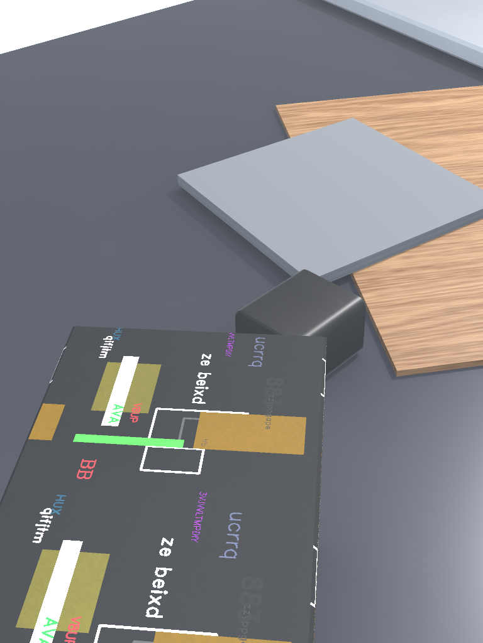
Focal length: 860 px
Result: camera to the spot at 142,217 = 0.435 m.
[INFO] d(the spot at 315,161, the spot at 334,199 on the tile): 0.041 m
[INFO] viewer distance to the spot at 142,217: 0.435 m
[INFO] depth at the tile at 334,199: 0.426 m
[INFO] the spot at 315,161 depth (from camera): 0.458 m
